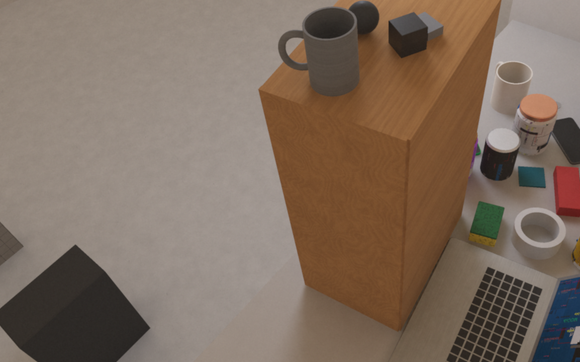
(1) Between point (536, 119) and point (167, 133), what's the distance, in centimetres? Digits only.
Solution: 195.6
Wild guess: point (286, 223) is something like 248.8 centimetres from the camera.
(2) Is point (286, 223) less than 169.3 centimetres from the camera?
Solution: no
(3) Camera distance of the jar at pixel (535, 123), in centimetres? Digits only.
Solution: 125.1
